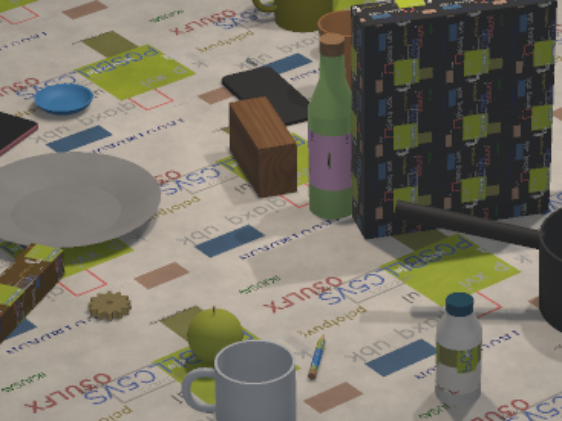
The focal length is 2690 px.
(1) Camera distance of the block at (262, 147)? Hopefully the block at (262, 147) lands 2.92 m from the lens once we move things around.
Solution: 3.3 m
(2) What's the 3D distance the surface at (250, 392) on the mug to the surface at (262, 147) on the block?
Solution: 0.54 m
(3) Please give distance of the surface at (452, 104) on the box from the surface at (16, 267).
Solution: 0.55 m
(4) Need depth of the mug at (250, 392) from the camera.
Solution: 2.84 m
